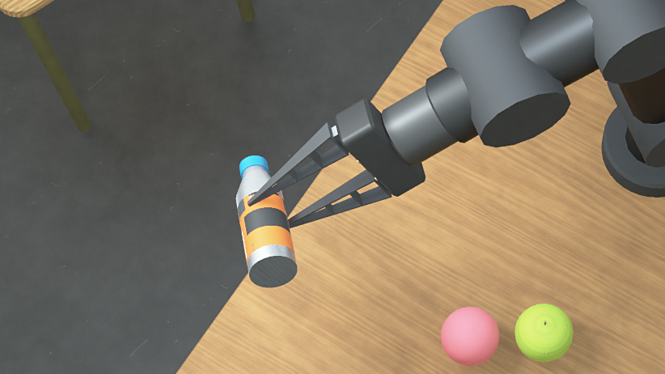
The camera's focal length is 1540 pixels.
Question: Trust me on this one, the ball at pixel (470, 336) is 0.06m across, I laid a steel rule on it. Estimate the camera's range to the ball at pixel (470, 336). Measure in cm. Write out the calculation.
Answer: True size ≈ 6.0 cm (as stated)
Edge pixels: (449, 315), (490, 356)
Size in pixels = sqrt((490 - 449)^2 + (356 - 315)^2) = 58 px
Distance from the camera = focal length * true size / size in pixels = 1540 * 6.0 / 58 = 159.3 cm
